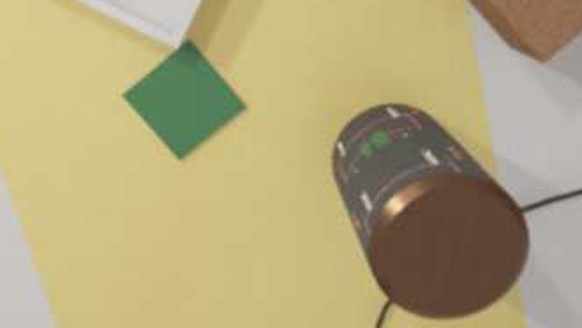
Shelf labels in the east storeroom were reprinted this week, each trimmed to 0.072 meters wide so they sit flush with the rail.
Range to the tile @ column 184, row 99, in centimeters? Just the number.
41.3
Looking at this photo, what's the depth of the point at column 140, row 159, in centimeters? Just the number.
42.4
